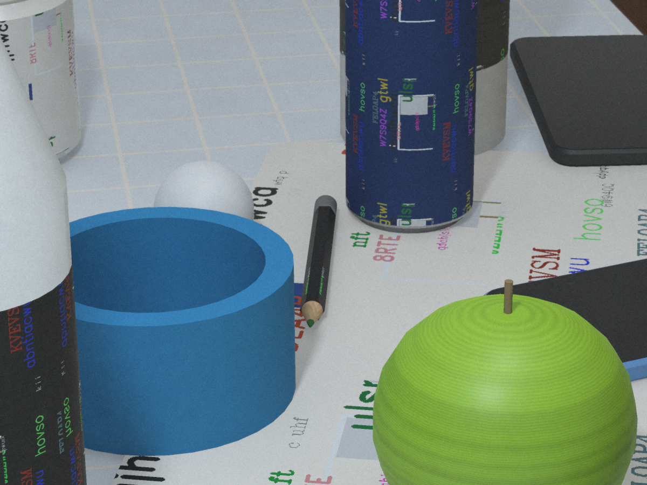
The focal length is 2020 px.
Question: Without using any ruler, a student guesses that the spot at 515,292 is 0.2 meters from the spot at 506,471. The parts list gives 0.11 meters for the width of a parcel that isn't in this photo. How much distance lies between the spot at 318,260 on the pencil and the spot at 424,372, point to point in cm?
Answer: Taking depth into account, the spot at 318,260 on the pencil and the spot at 424,372 are 20.1 cm apart.

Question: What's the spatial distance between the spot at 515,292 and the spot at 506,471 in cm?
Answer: Taking depth into account, the spot at 515,292 and the spot at 506,471 are 18.9 cm apart.

